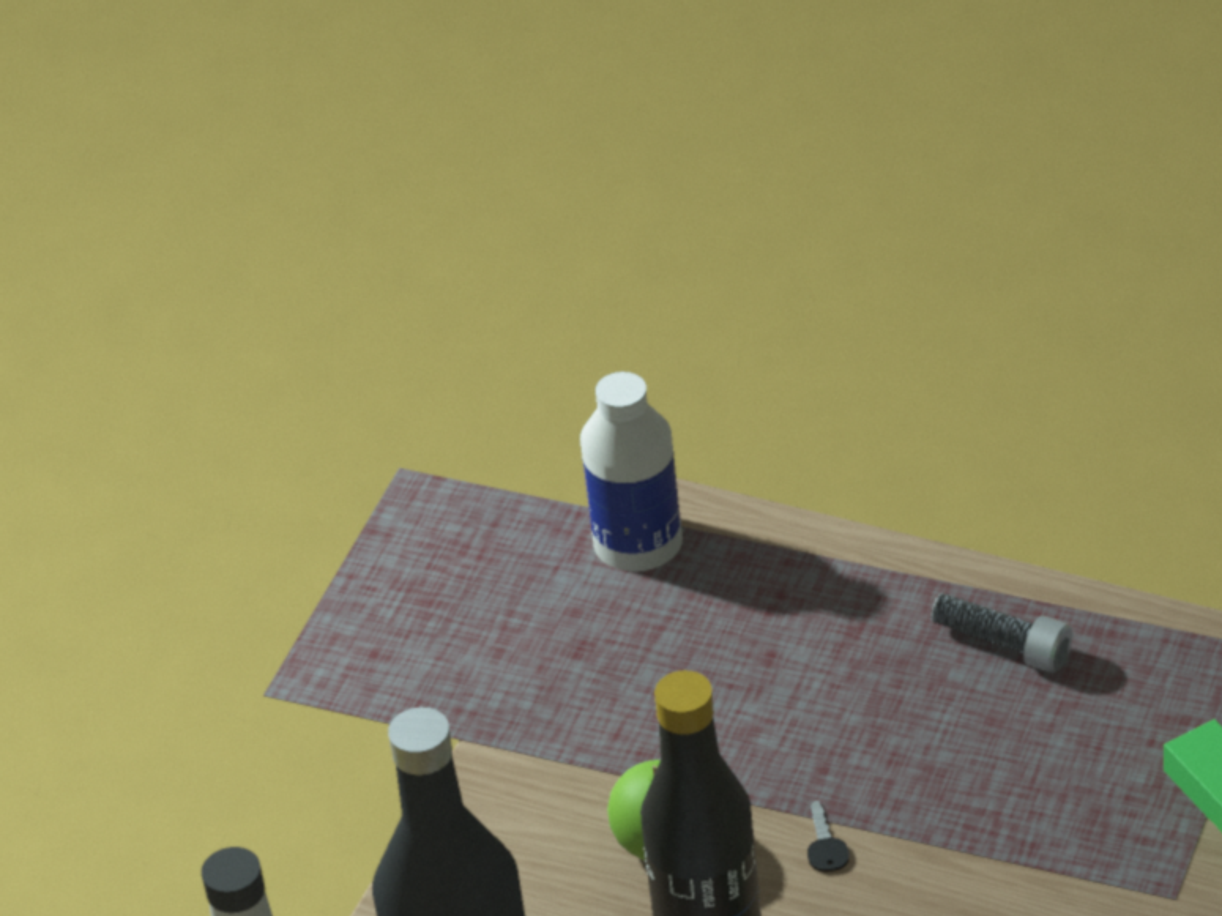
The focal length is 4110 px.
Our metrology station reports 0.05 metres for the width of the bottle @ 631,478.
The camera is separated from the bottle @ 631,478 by 2.28 metres.
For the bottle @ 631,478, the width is 0.05 metres.
